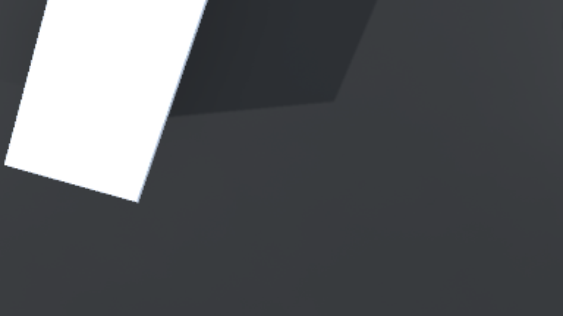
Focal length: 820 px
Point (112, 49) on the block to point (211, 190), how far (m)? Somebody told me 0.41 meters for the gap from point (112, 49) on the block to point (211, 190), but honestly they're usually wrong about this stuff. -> 0.11
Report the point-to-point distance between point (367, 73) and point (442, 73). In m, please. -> 0.03
